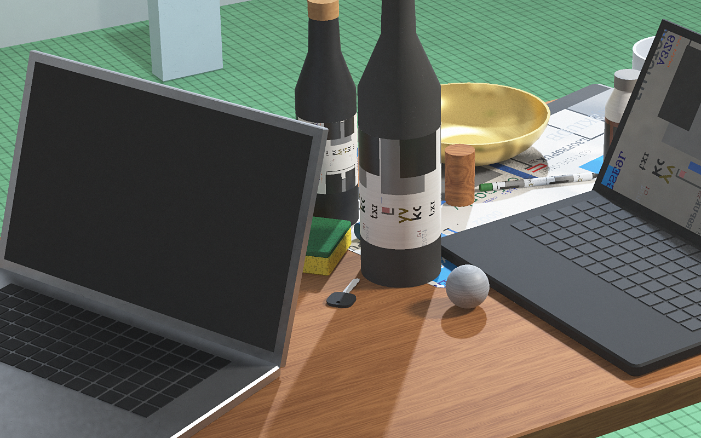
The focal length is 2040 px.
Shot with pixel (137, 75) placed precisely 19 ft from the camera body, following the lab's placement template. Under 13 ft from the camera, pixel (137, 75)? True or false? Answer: false
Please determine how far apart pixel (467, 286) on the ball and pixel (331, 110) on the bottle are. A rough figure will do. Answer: 1 ft
